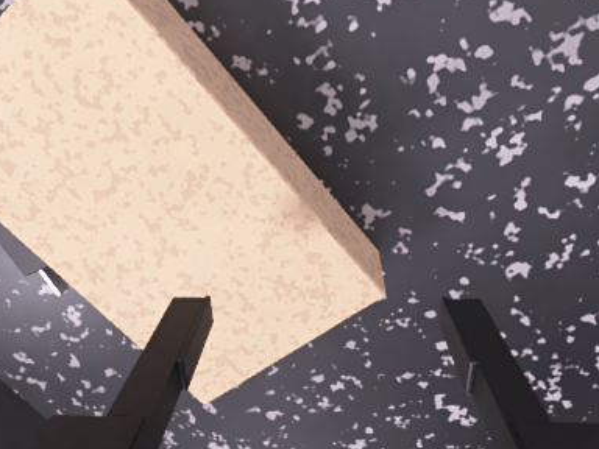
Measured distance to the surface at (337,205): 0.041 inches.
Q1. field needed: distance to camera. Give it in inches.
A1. Roughly 6.9 inches. The 0.041 inches figure must have the wrong number or unit.

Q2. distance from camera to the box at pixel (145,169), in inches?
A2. 5.6 inches

